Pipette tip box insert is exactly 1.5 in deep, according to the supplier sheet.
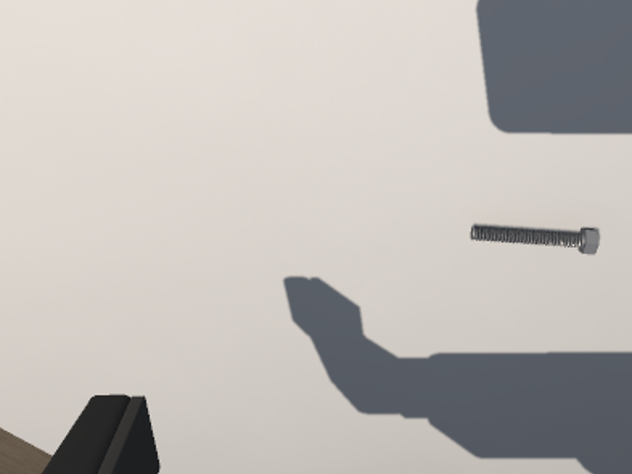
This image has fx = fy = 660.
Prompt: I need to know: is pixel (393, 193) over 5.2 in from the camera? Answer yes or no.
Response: yes

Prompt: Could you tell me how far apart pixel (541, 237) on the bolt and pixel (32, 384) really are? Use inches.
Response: 6.8 in

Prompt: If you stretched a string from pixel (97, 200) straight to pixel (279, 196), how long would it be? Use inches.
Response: 1.8 in

